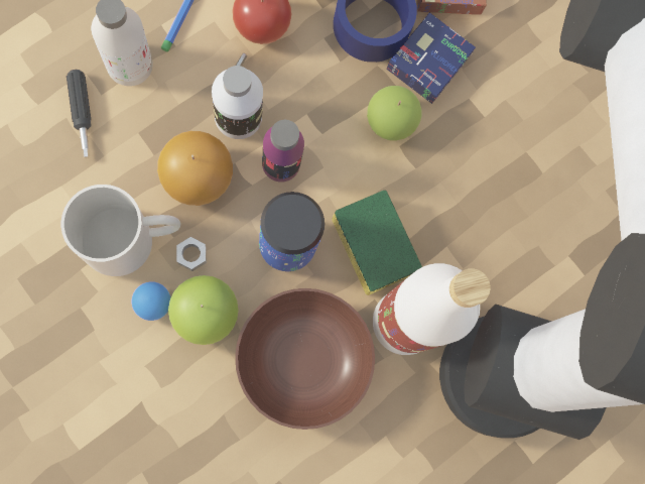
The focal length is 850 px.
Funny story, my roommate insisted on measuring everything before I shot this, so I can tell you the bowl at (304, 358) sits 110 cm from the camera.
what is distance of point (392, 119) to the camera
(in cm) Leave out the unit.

110.9

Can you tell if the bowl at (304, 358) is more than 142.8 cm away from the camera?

Nope.

